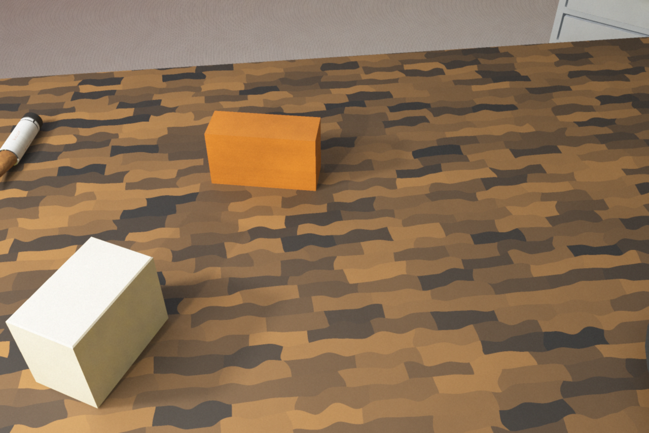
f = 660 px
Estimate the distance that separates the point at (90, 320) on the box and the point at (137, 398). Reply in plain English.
The distance is about 2.3 in.
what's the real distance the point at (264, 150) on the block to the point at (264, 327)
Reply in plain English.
About 5.5 in.
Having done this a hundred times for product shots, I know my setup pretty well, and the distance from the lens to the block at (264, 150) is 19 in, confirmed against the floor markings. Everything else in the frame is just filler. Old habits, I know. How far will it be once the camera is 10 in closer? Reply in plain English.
It works out to 9 in.
